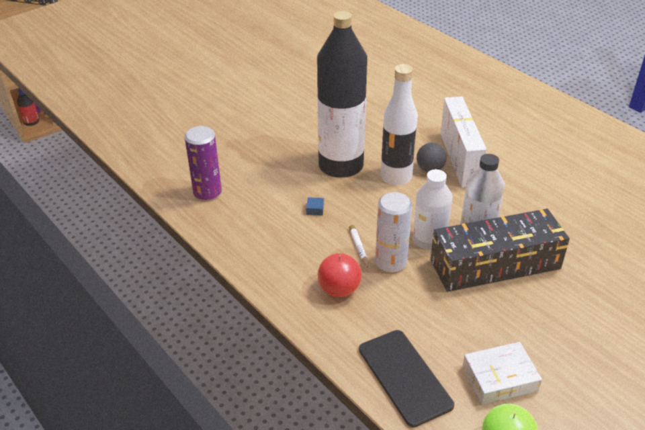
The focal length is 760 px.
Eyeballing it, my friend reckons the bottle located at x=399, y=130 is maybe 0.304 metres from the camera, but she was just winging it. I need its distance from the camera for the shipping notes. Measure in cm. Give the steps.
Real span ≈ 5.8 cm
Endpoints: (383, 123), (416, 125)
Apparent span = √((416 - 383)² + (125 - 123)²) = 33 px
Depth = focal length · real span / apparent span = 760 · 5.8 / 33 = 133.6 cm
